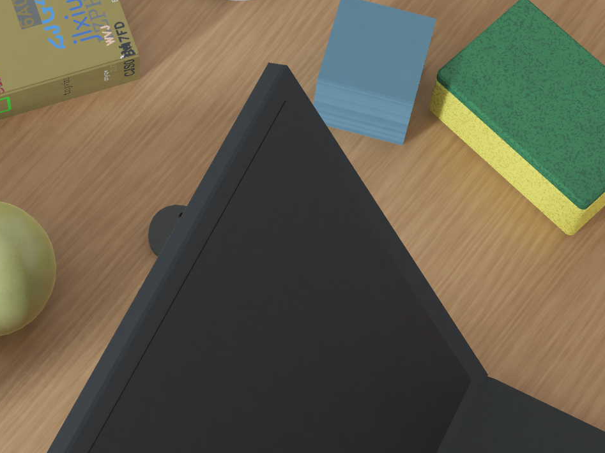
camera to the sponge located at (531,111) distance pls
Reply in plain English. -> Around 82.3 cm.
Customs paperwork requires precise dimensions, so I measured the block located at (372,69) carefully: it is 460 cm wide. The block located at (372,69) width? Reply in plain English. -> 460 cm can't be right. It looks like about 4.2 cm.
